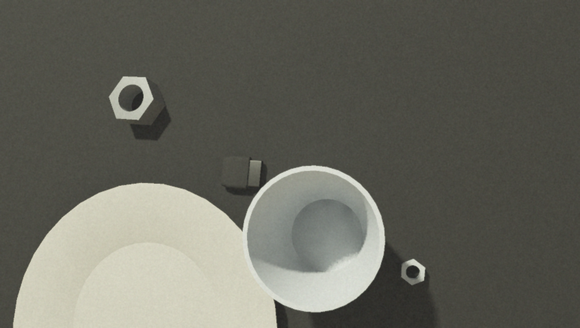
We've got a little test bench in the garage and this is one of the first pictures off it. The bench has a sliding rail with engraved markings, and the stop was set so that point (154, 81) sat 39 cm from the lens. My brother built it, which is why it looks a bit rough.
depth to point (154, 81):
39 cm
